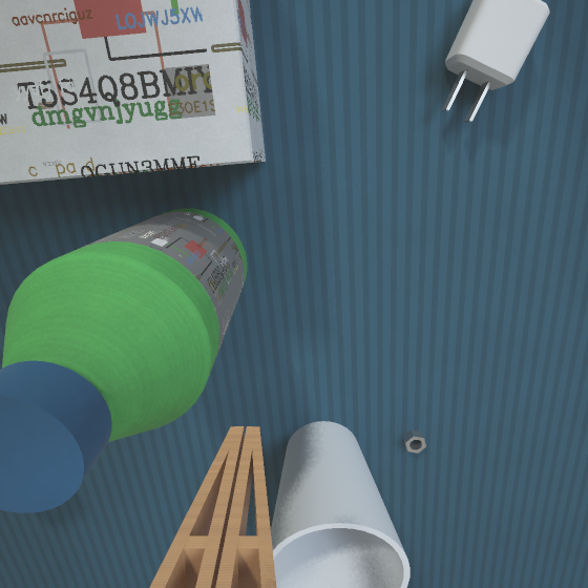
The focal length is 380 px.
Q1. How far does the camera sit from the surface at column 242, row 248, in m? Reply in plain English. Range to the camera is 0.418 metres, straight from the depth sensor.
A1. The surface at column 242, row 248 is at a depth of 0.418 metres.

